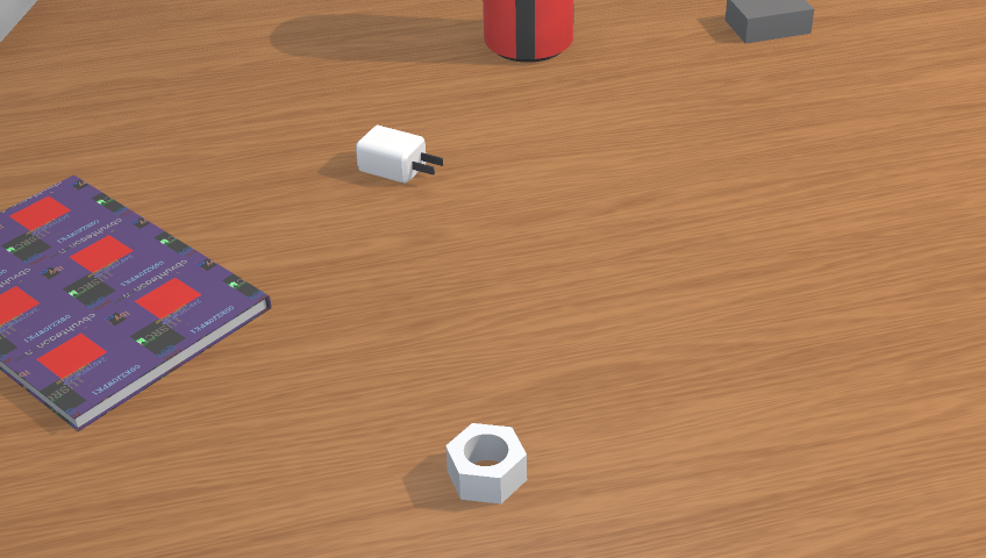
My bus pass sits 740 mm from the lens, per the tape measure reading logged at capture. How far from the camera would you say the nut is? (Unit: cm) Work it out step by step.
Actual span ≈ 4.2 cm
Edge pixels: (447, 463), (526, 463)
Span in the image = 526 − 447 = 79 px
Focal length ≈ 1340 px
Depth = focal length × actual span ÷ span in the image = 1340 × 4.2 ÷ 79 = 71.2 cm
